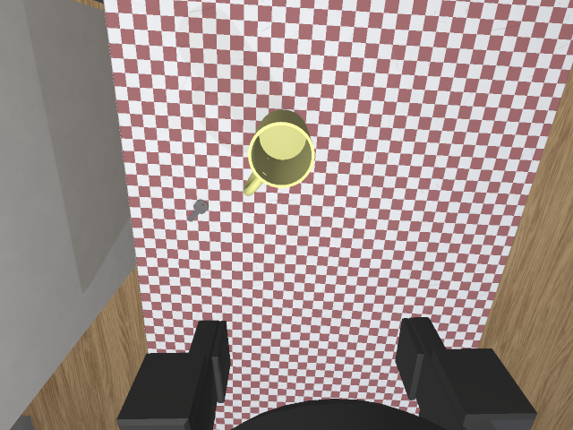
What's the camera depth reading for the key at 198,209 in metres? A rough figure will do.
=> 0.48
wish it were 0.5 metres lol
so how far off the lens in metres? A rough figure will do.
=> 0.48
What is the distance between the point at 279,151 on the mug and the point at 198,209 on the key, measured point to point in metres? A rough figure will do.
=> 0.14
